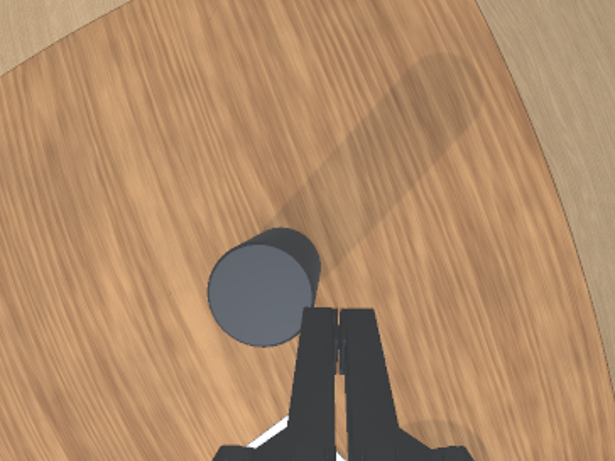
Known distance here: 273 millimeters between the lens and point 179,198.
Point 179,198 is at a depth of 273 millimeters.
